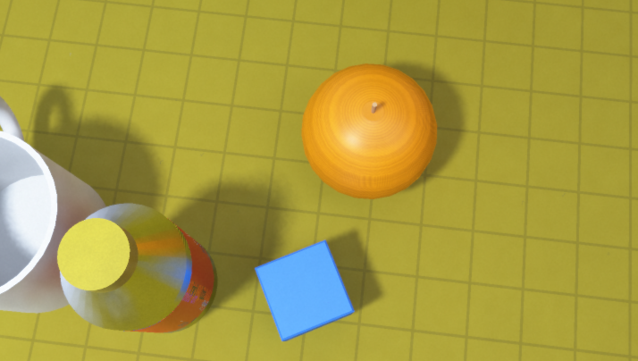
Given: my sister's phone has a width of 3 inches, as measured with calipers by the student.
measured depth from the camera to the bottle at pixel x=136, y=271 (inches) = 11
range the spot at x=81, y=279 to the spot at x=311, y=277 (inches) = 5
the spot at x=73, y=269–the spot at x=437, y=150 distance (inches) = 10
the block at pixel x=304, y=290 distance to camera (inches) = 14
